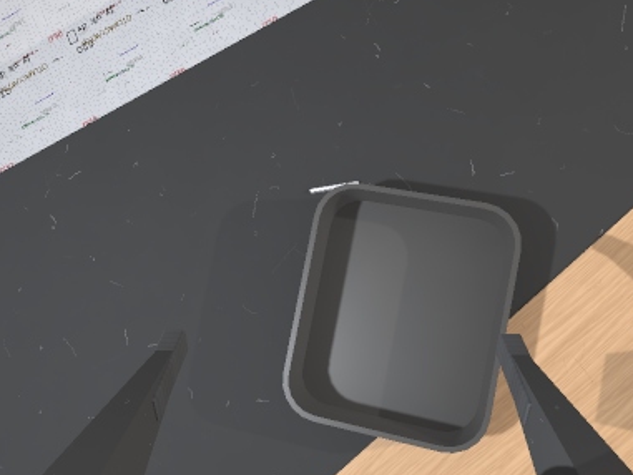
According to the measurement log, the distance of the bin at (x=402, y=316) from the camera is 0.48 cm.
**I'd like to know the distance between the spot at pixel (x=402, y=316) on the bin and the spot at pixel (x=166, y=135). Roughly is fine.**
0.3 metres

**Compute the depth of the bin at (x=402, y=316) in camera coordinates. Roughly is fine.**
It looks closer to 0.48 metres, so I'd double-check that 0.48 cm.

